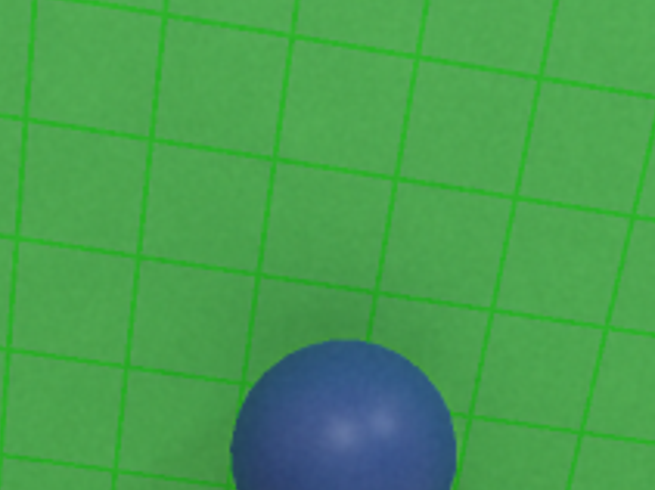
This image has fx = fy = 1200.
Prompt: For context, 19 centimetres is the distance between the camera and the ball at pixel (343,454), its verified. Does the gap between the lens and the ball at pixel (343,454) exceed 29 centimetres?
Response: no

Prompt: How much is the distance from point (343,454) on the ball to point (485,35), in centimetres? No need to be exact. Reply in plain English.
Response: I get 8 centimetres.

